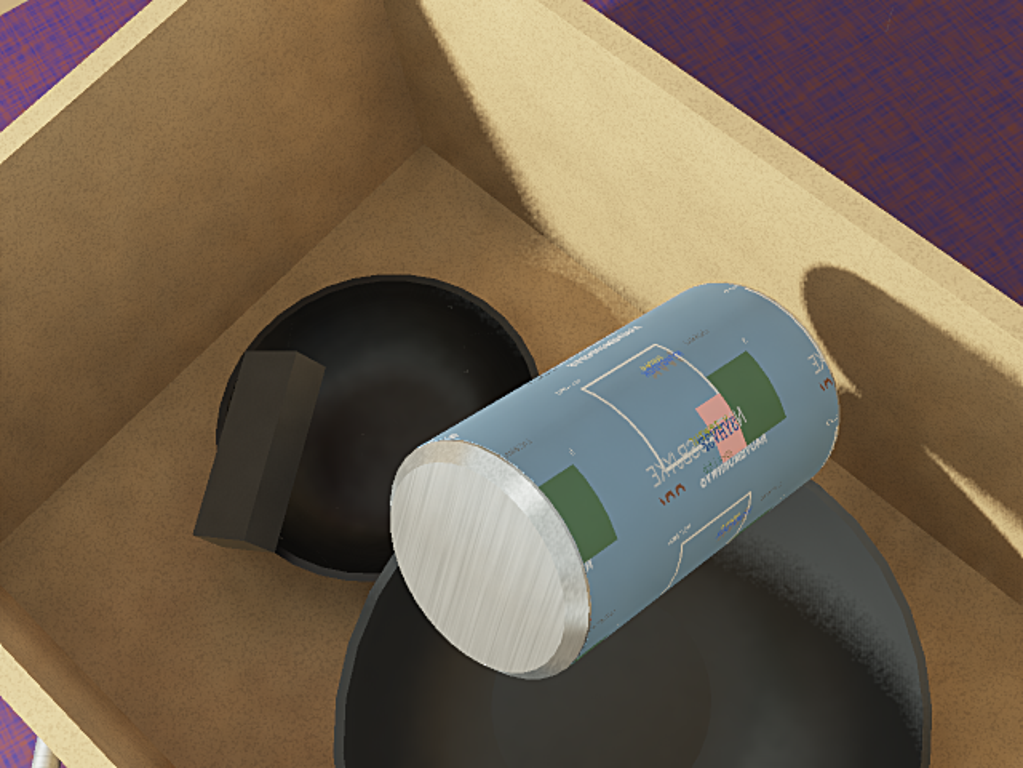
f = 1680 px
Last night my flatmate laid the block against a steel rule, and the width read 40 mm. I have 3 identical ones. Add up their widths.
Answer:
120 mm
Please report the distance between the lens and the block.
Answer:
approx. 787 mm
